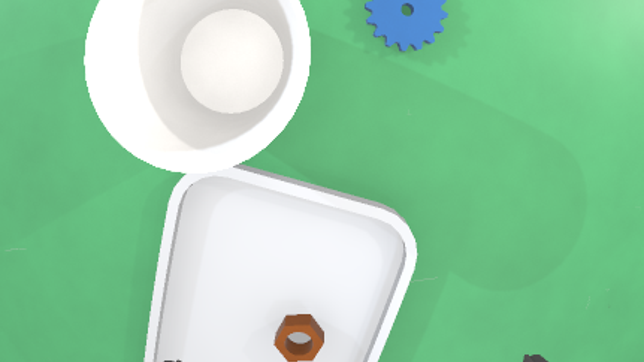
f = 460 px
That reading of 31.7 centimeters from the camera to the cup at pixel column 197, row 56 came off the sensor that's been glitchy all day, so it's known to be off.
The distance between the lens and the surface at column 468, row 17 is 23.4 centimeters.
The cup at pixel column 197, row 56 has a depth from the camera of 23.5 centimeters.
